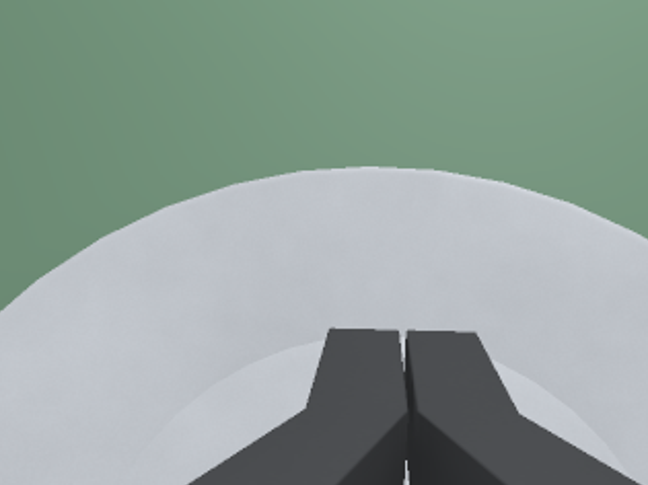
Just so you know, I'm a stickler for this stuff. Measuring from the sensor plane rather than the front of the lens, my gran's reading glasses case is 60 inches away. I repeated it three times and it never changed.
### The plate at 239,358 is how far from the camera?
10.2 inches

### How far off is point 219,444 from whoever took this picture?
9.5 inches

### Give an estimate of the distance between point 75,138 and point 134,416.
5.2 inches

